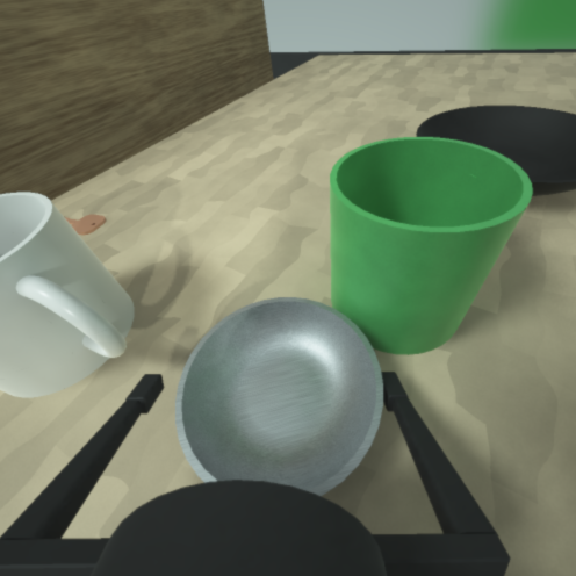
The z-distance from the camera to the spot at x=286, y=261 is 22.1 centimetres.
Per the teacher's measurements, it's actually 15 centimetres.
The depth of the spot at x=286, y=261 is 15 centimetres.
